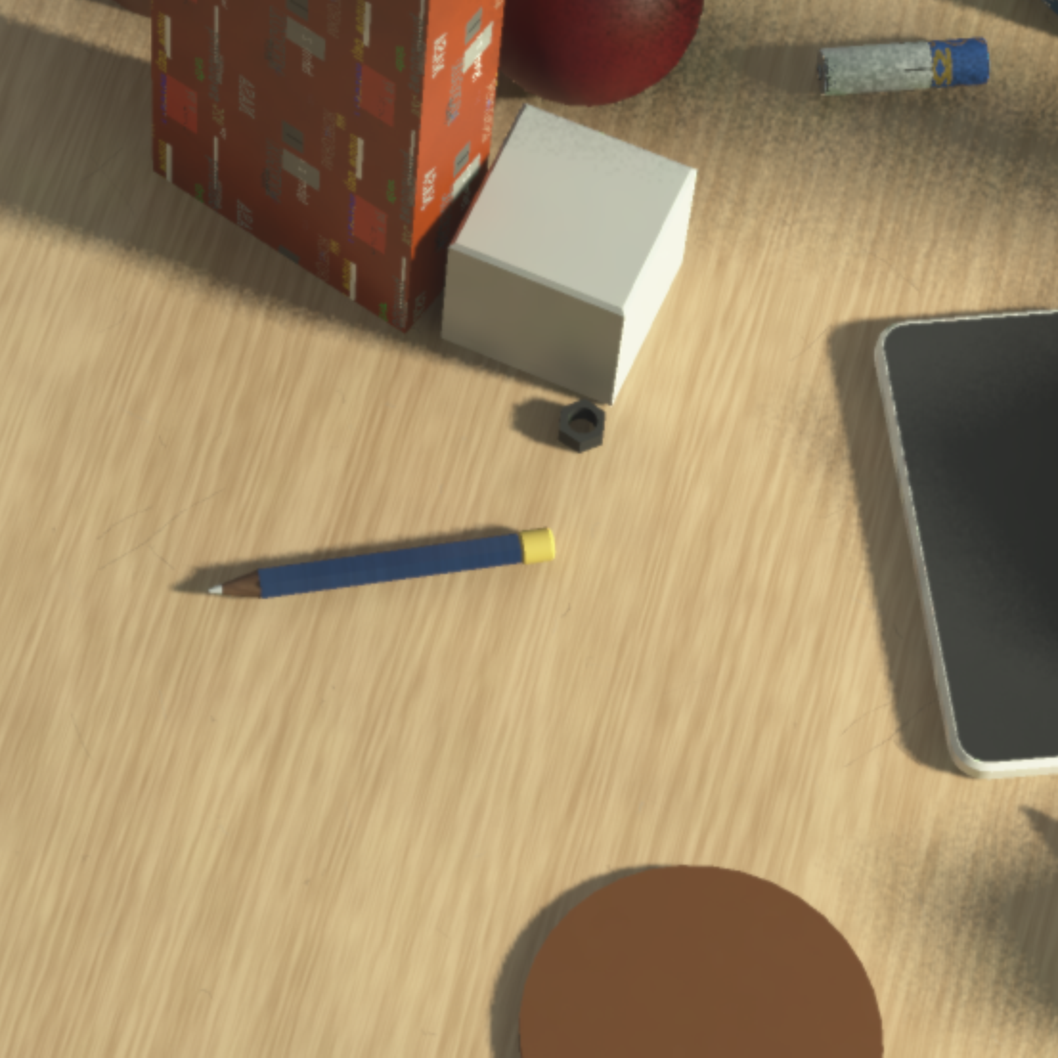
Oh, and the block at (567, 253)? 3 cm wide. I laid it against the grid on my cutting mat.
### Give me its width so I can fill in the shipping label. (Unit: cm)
3

